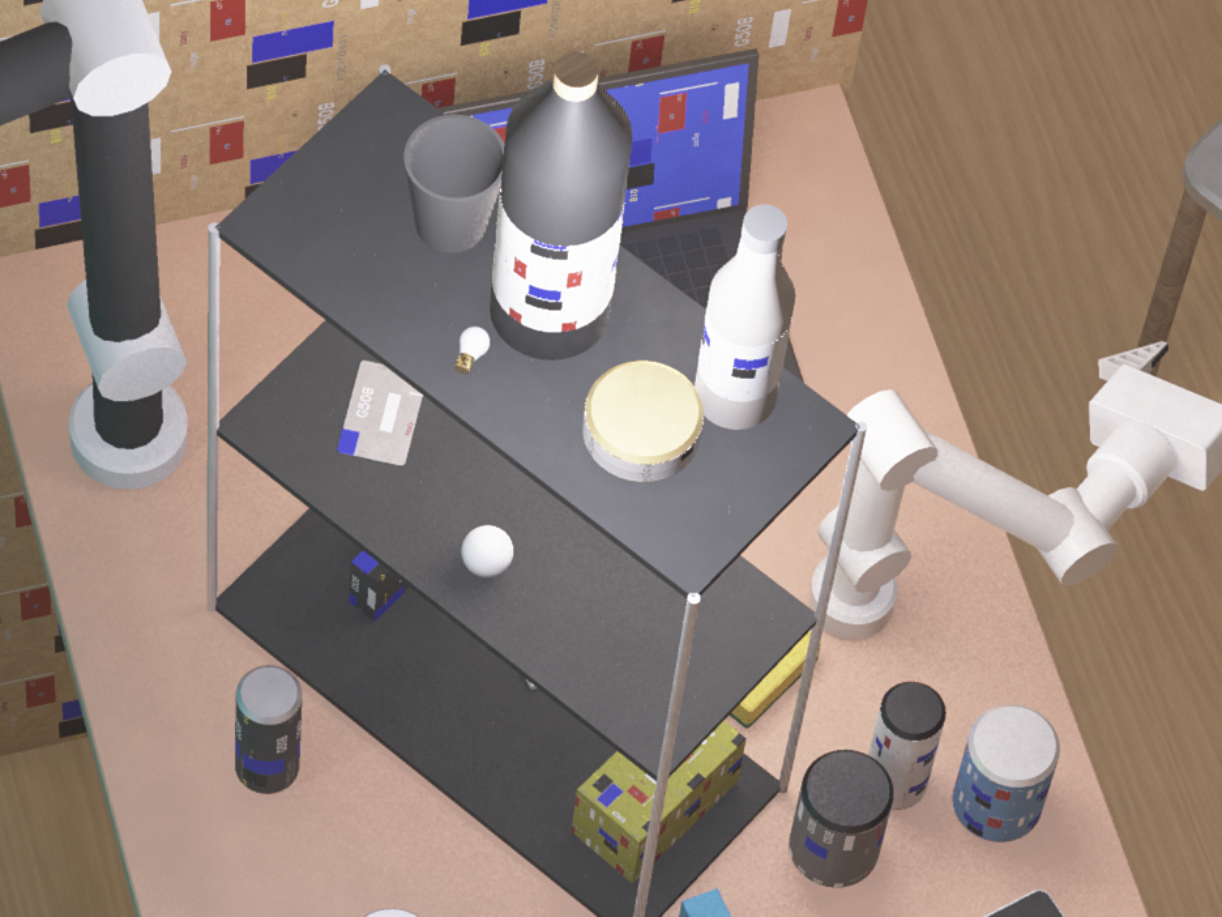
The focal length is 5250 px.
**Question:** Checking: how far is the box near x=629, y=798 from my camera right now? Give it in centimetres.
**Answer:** The box near x=629, y=798 is at a depth of 419 cm.

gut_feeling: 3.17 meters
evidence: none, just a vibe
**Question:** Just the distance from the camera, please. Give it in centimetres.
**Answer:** Relative to the camera, the box near x=629, y=798 sits at a depth of 419 cm.

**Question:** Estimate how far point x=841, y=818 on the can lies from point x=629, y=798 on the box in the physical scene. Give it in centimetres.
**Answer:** Between point x=629, y=798 on the box and point x=841, y=818 on the can, the distance is 17 cm.

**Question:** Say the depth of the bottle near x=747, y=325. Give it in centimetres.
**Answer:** In camera coordinates, the bottle near x=747, y=325 has a depth of 367 cm.

